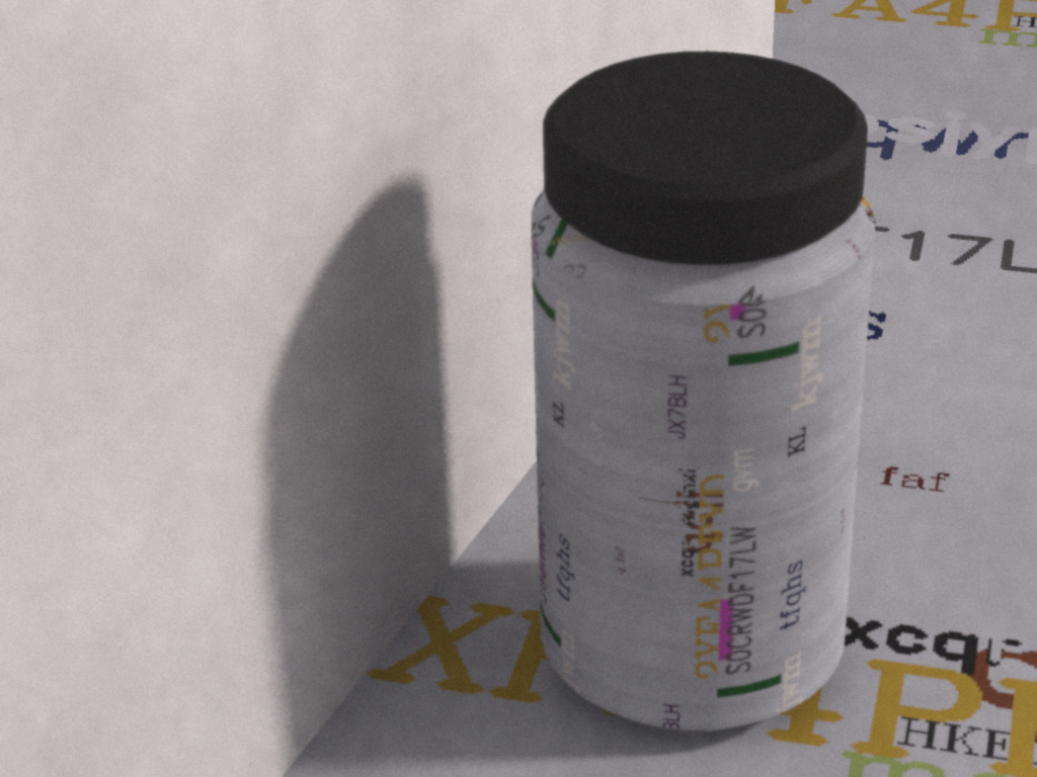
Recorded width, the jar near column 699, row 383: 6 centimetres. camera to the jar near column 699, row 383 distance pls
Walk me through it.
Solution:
Actual size = 6.0 cm, as given
Opposite edges: (535, 391), (862, 391)
Apparent size = 862 - 535 = 327 px
Focal length ≈ 2190 px
Depth = focal length · actual size / apparent size = 2190 · 6.0 / 327 = 40.2 cm
